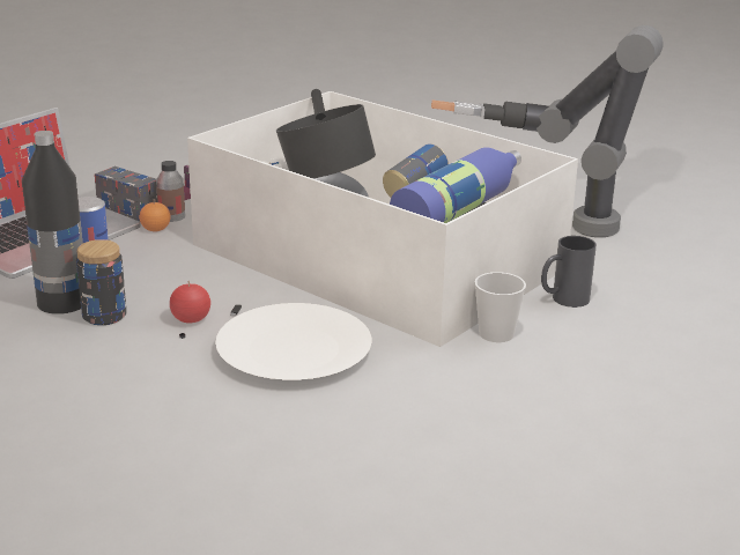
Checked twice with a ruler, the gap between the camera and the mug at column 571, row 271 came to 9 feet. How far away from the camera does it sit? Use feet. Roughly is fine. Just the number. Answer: 9
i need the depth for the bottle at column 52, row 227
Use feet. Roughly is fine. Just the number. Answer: 9
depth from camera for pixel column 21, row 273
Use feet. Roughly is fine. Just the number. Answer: 9
